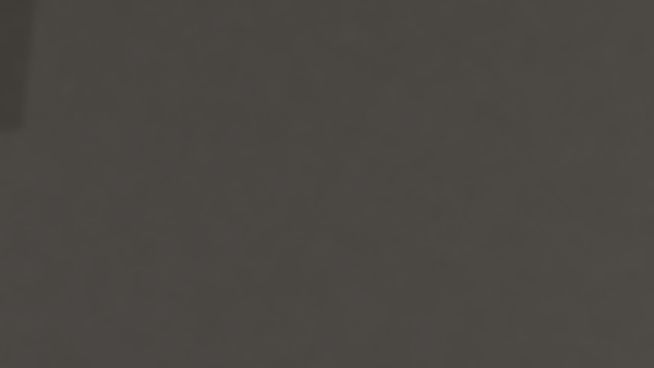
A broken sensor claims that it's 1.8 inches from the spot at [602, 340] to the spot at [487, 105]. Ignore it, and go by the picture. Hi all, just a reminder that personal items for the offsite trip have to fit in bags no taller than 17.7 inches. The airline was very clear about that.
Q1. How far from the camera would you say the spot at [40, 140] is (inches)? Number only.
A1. 7.7

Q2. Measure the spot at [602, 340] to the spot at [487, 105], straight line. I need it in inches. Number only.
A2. 2.4

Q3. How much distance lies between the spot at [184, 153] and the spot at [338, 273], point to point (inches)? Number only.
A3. 1.7

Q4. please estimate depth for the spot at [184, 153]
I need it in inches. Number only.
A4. 7.8

